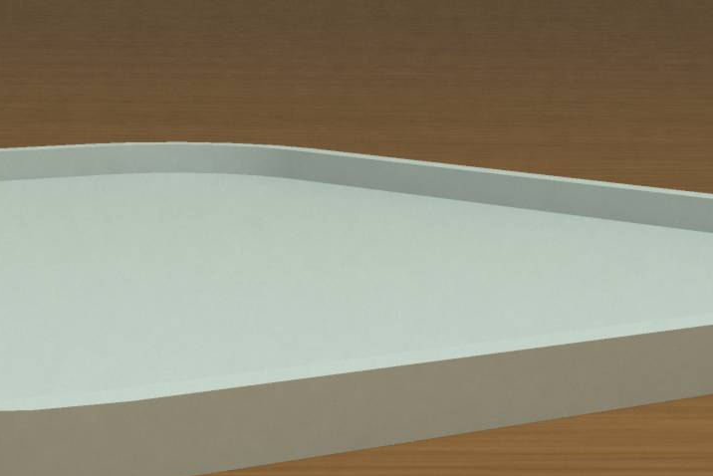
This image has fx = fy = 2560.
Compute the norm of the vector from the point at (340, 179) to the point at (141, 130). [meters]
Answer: approximately 0.223 m
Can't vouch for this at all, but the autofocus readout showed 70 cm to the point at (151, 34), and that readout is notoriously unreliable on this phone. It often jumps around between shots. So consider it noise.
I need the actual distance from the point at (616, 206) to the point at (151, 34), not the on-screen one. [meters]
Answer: approximately 1.127 m
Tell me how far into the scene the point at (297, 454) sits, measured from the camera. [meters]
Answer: approximately 0.338 m
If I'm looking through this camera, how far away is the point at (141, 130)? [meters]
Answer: approximately 0.887 m
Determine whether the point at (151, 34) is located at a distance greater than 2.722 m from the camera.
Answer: no
